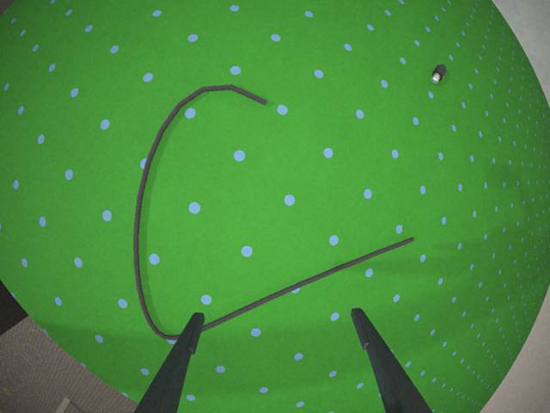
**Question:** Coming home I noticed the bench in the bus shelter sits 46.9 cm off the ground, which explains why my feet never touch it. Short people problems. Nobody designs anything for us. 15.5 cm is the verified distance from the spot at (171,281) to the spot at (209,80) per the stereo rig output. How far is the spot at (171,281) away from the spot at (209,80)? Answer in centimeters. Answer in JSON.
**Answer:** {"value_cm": 15.5}

